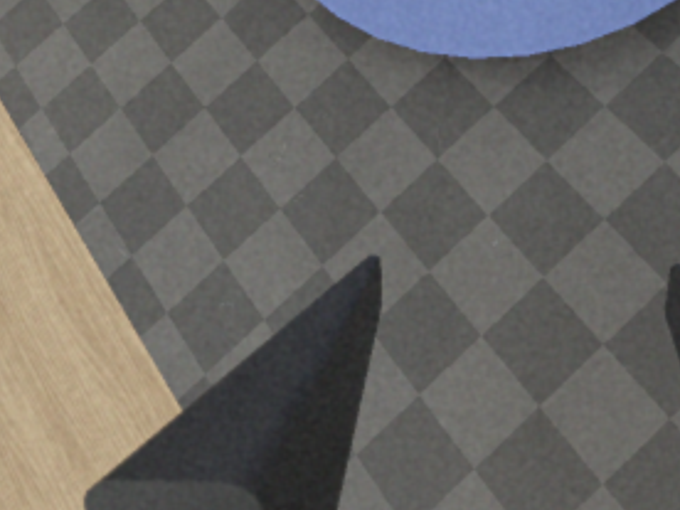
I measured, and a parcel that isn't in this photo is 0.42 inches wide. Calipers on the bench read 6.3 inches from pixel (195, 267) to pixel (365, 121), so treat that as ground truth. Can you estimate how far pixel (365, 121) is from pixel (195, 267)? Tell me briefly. Straight line: 6.3 inches.
